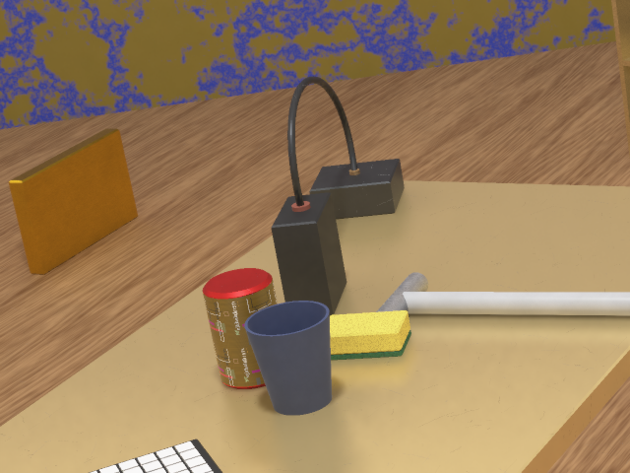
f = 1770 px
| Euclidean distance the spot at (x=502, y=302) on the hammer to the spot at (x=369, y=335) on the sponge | 0.15 m |
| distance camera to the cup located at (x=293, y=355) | 1.74 m |
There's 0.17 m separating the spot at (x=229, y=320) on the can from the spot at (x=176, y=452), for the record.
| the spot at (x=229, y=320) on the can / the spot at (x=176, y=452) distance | 0.17 m |
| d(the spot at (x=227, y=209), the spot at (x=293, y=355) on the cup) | 2.57 m |
